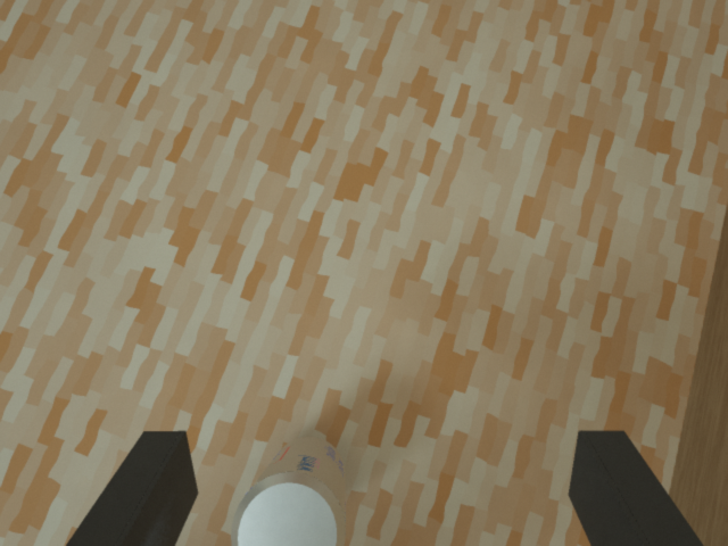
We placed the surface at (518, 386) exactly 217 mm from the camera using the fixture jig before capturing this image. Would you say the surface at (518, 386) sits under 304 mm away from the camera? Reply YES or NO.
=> YES.
